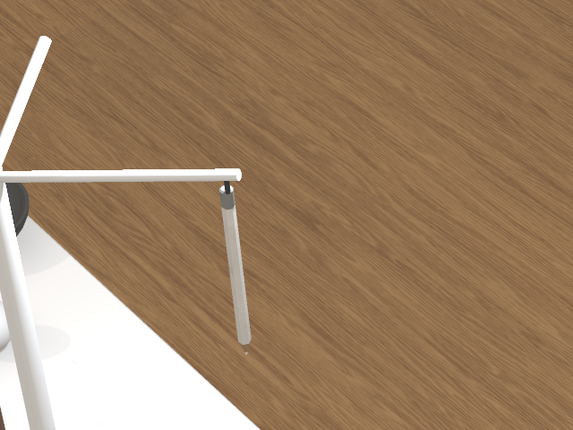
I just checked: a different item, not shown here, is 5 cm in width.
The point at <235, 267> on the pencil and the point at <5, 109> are 194 cm apart.
